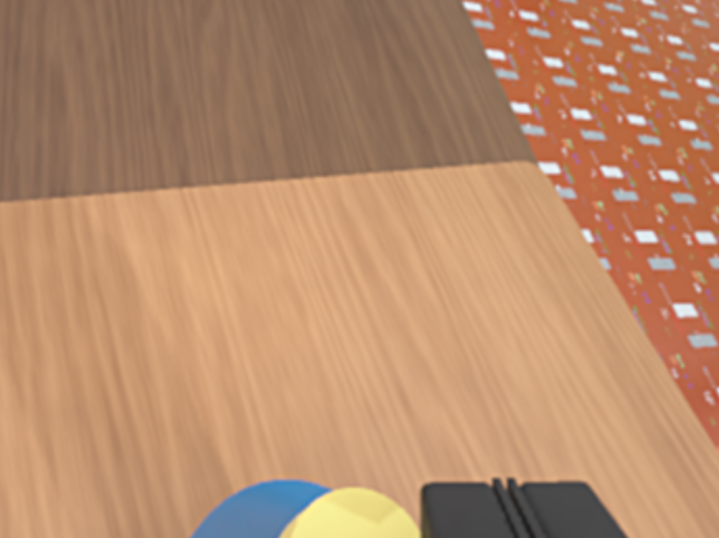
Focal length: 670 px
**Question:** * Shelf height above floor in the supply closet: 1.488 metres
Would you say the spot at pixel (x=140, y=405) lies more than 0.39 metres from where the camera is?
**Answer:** No

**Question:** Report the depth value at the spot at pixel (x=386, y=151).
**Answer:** Approx. 0.437 metres

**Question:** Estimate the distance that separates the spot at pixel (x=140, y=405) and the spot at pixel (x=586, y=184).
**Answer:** Approx. 1.983 metres

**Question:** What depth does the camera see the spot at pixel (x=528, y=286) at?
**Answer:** Approx. 0.415 metres

